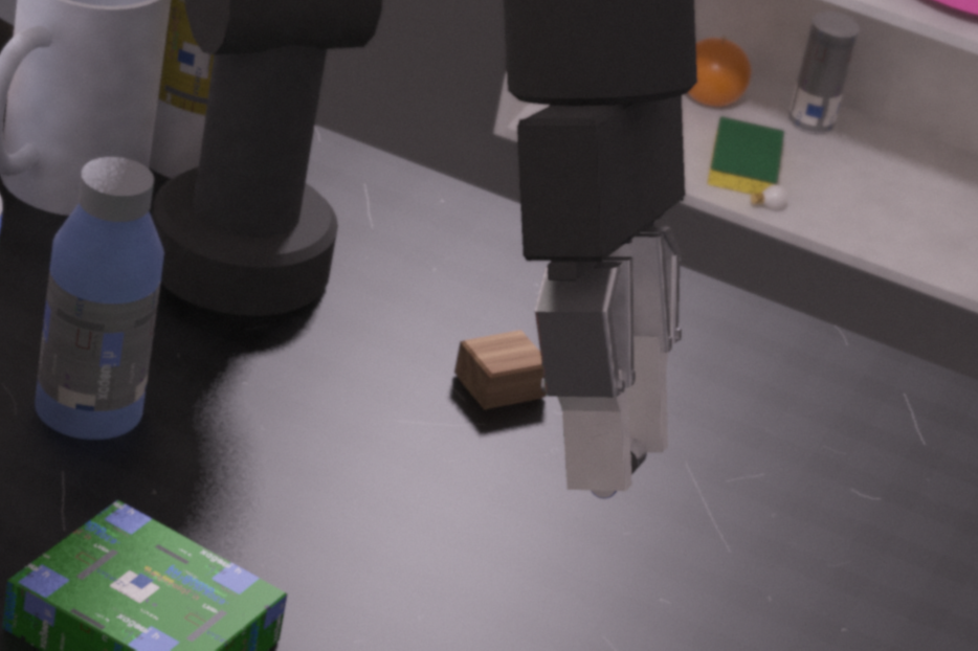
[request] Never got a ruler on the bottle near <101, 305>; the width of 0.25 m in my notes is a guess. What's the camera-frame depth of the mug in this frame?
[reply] About 1.44 m.
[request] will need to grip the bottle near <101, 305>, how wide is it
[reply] Somewhere near 0.05 m.
